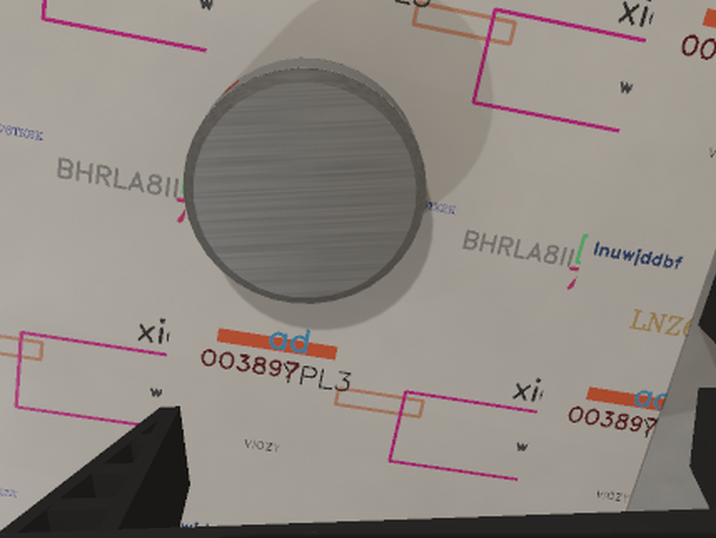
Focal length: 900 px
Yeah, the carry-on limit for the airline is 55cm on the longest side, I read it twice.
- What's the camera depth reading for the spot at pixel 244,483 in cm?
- 39.4cm
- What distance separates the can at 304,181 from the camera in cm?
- 31.2cm
